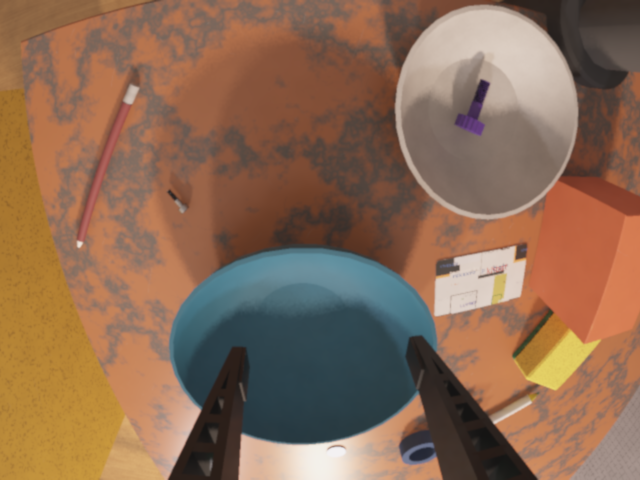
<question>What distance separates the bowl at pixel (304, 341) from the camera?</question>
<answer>11.2 inches</answer>
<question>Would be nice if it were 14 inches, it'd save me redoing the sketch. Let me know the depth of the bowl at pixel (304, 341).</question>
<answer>11.2 inches</answer>
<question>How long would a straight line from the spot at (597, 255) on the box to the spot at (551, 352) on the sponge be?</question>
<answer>5 inches</answer>
